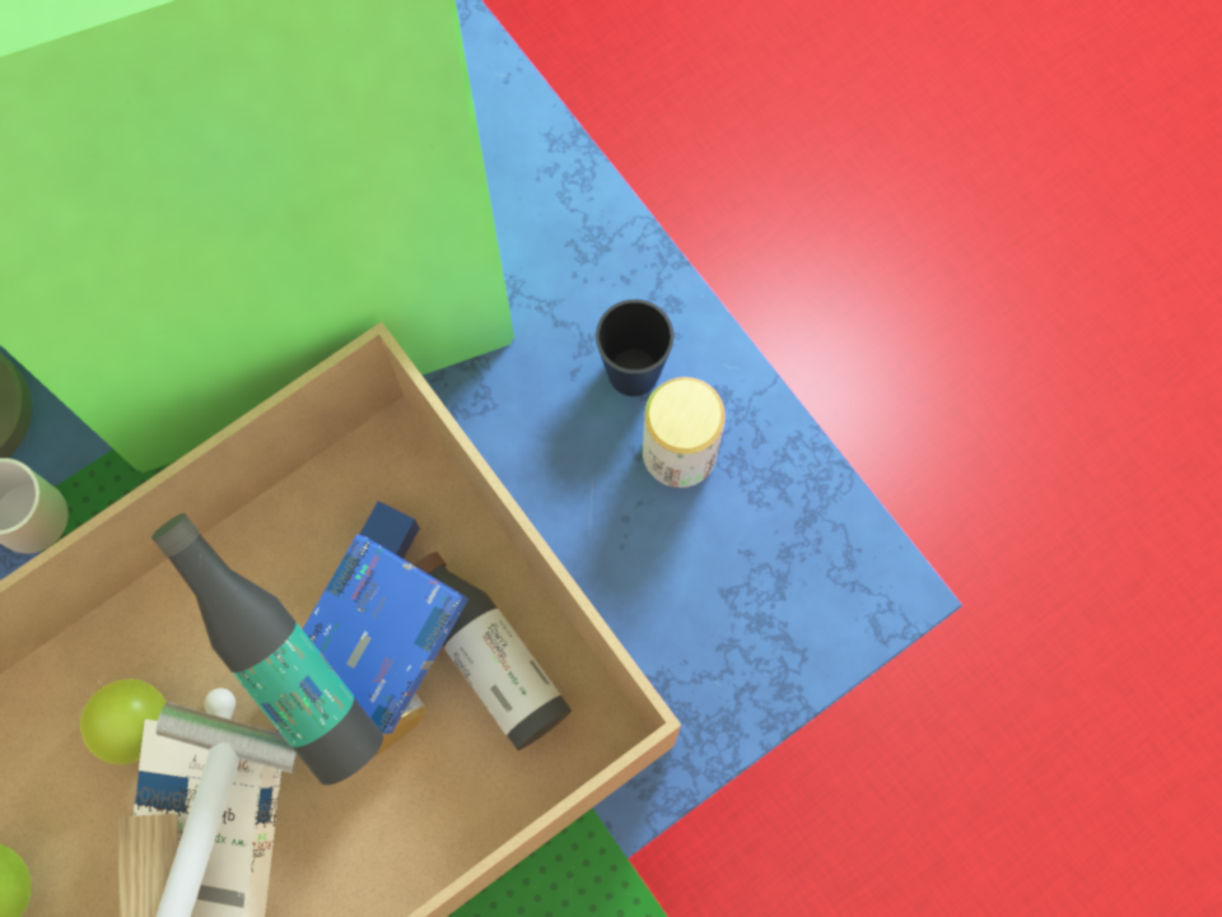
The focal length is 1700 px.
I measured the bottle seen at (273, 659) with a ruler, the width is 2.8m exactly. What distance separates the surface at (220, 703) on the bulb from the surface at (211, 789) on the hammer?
Estimated: 0.14m.
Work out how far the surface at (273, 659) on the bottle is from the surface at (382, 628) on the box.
I'd say 0.13m.
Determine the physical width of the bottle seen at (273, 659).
Roughly 0.06m. The 2.8m figure must have the wrong number or unit.
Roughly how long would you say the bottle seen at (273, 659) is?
My estimate is 0.24m.
